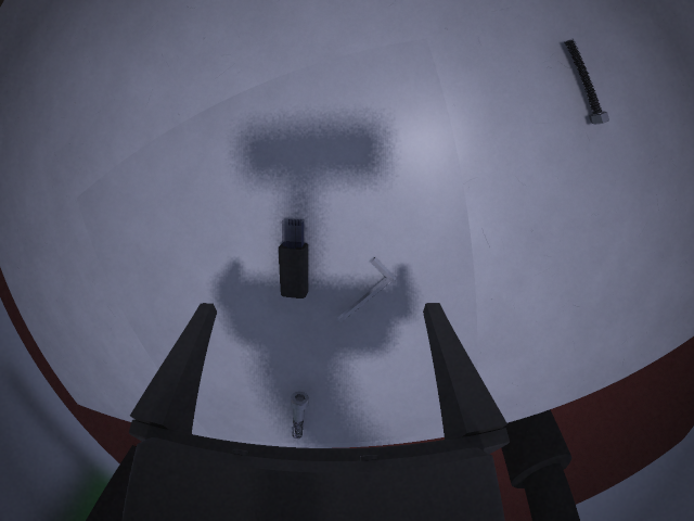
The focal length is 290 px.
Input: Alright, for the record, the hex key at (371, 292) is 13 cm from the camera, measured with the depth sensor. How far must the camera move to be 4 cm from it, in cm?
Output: 9 cm
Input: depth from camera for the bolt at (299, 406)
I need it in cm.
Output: ~15.5 cm
